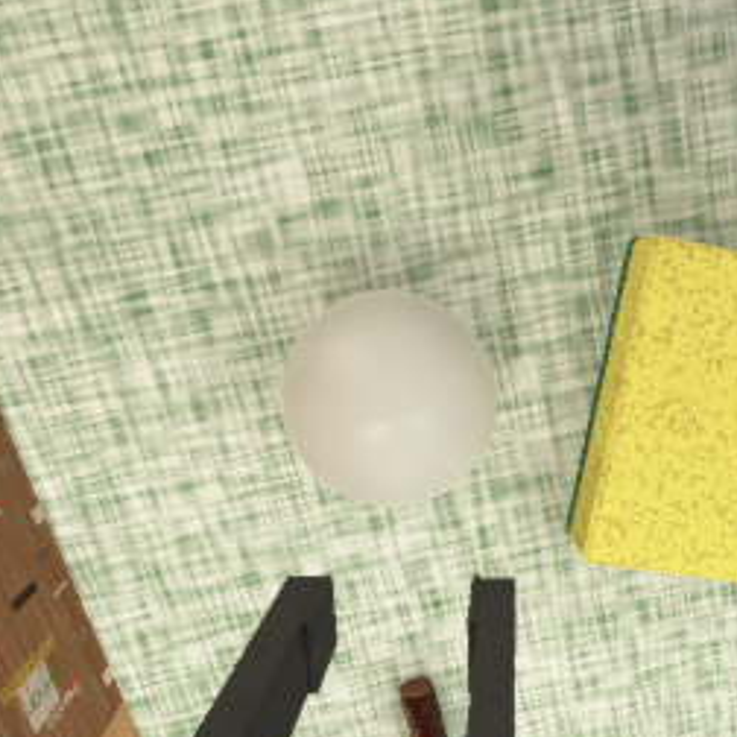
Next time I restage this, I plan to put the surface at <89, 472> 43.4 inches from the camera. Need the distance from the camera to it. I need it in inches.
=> roughly 10.3 inches
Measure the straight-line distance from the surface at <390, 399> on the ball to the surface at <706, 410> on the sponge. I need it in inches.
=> roughly 3.6 inches
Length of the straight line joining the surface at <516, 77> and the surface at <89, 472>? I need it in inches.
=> roughly 6.5 inches
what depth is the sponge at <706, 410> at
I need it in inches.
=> roughly 8.9 inches
